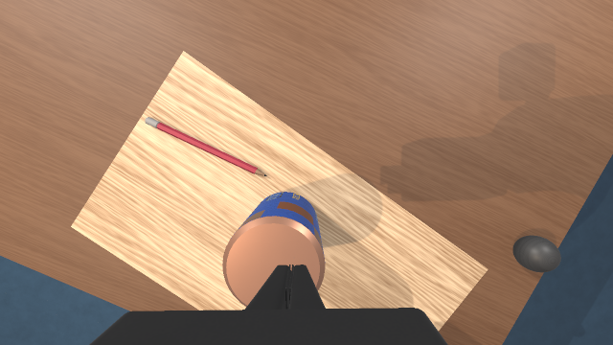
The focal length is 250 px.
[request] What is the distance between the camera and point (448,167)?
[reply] 27.9 centimeters
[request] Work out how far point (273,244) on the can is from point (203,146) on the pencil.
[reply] 15.2 centimeters
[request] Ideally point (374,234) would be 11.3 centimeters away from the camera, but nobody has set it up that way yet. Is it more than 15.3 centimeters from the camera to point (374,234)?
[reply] yes
